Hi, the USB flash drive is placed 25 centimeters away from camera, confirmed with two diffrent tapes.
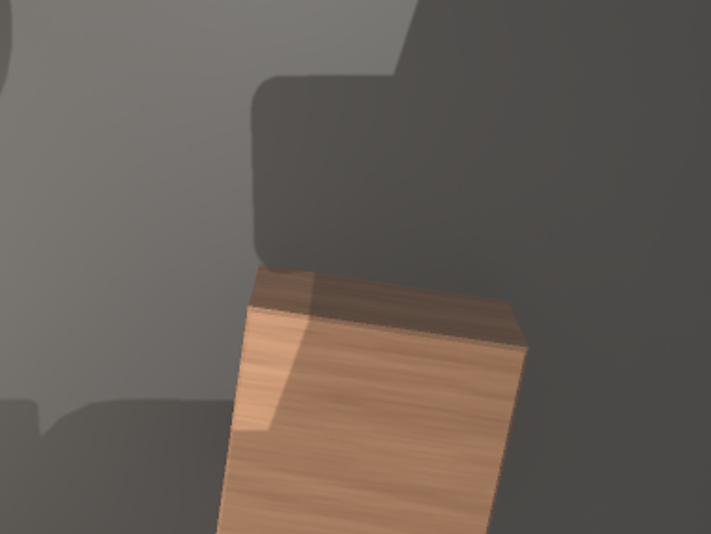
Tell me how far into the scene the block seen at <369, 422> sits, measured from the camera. 15 centimeters
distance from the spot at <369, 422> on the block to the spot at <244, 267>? 3.5 centimeters
